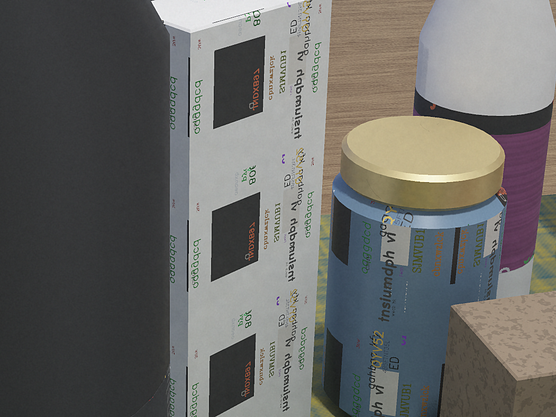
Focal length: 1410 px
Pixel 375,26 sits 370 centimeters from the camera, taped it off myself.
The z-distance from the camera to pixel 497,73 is 57.9 centimeters.
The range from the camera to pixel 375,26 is 370 centimeters.
